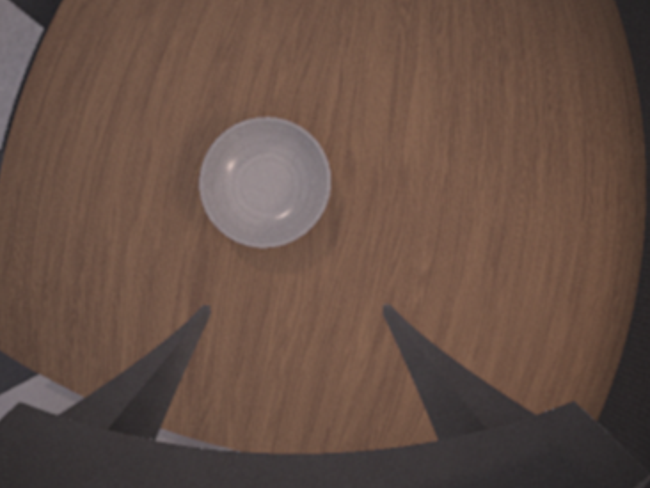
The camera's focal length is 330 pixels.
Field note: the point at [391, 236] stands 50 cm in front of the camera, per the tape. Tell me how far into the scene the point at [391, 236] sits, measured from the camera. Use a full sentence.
The point at [391, 236] has a depth from the camera of 50 cm.
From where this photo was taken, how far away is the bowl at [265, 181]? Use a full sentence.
The camera is separated from the bowl at [265, 181] by 47.7 cm.
